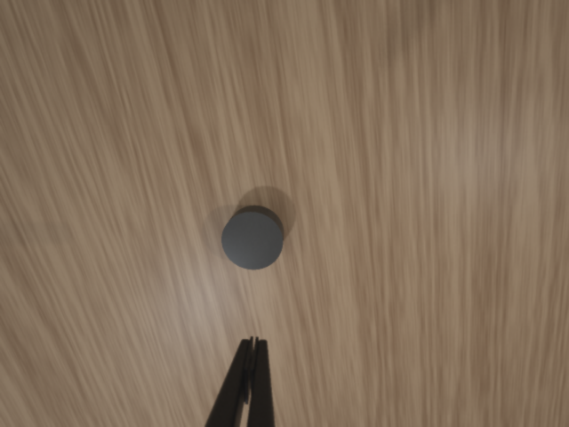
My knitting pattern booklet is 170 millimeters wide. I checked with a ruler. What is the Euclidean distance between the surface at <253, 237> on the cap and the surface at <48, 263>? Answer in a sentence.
The Euclidean distance from the surface at <253, 237> on the cap to the surface at <48, 263> measures 192 millimeters.
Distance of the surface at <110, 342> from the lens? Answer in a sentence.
The distance between the lens and the surface at <110, 342> is 275 millimeters.
